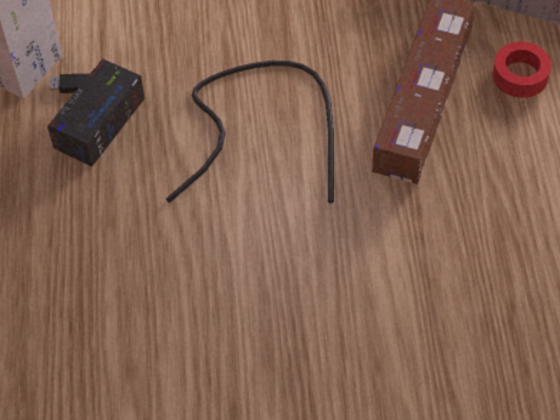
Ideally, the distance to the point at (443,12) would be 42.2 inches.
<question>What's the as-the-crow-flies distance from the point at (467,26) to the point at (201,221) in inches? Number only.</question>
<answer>12.1</answer>
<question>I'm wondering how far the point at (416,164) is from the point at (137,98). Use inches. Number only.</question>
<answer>10.4</answer>
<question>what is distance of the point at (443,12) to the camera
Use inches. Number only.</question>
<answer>48.8</answer>
